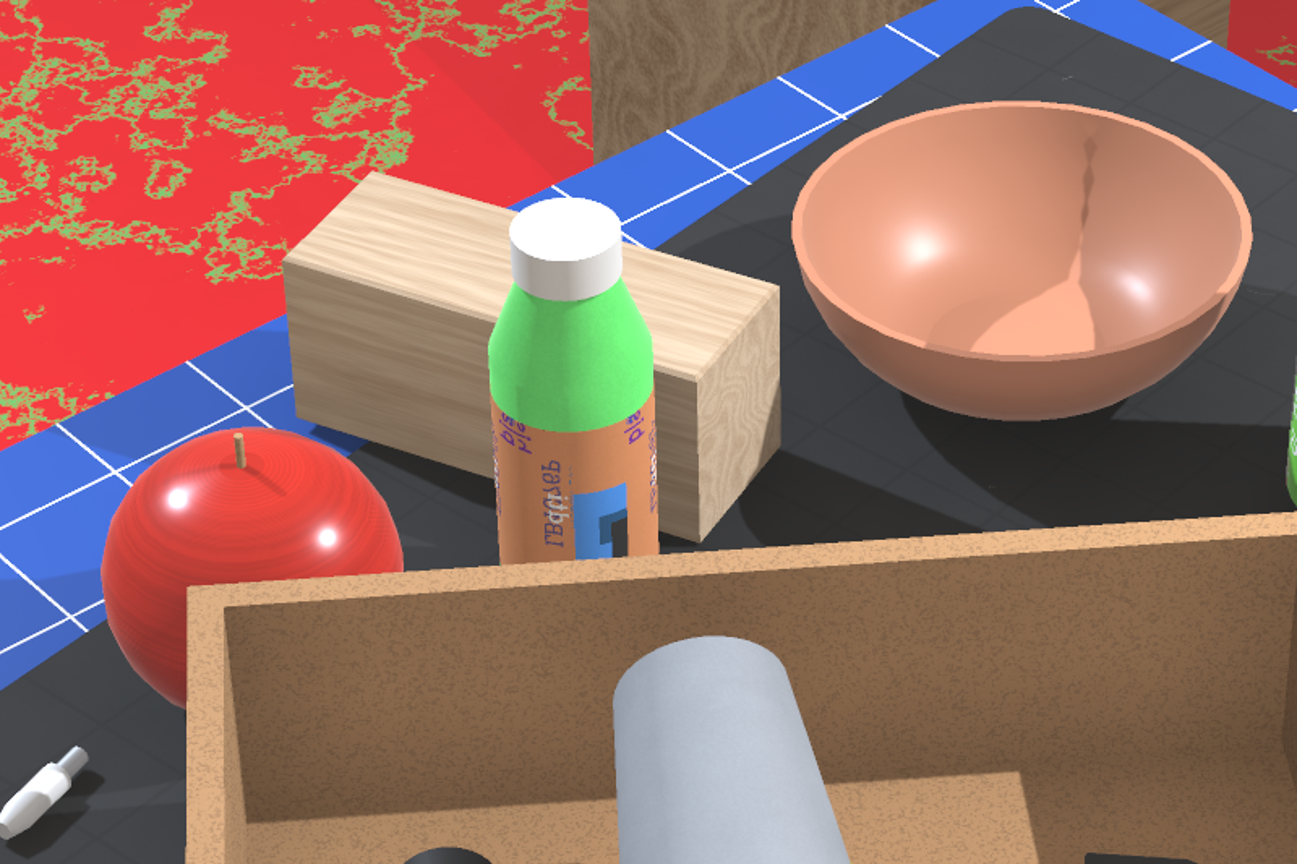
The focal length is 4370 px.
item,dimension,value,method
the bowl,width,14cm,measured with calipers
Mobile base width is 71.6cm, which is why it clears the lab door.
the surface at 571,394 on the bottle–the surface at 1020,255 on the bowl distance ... 24.9cm.
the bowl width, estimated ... 14cm.
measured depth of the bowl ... 144.7cm.
